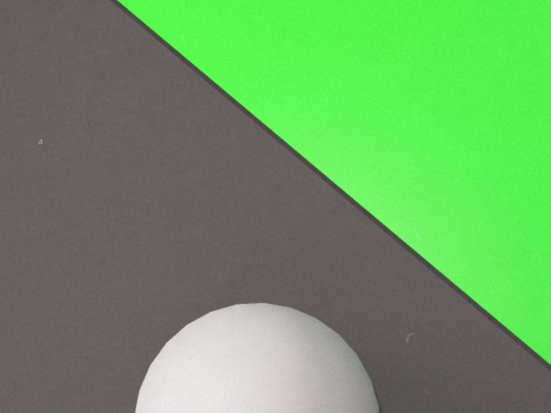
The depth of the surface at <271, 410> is 26.1 centimeters.
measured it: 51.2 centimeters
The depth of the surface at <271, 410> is 51.2 centimeters.
